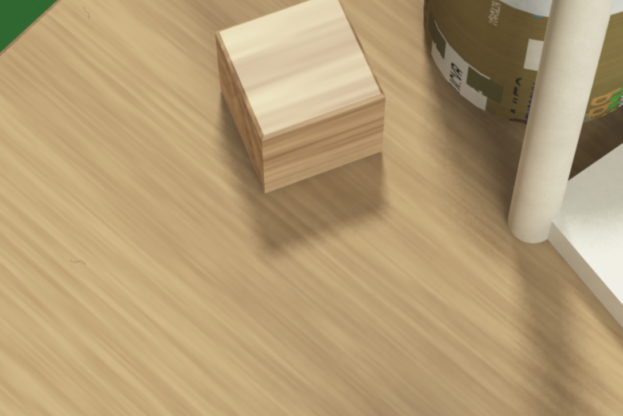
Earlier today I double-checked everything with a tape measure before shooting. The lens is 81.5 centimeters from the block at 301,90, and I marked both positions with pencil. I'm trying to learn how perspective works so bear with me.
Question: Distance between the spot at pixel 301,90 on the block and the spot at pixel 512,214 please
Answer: Approximately 9.9 centimeters

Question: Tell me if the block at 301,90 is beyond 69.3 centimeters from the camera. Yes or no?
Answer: Yes

